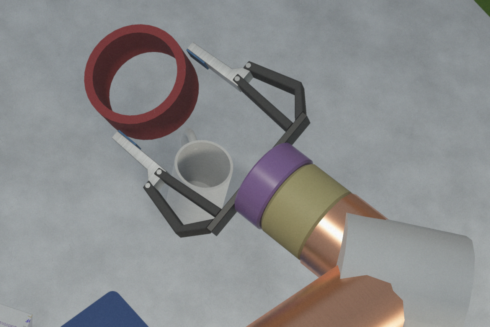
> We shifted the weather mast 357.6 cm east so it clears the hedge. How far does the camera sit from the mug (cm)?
139.8 cm
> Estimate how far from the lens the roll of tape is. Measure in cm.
107.2 cm
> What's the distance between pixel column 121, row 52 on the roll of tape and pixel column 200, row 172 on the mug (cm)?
34.9 cm
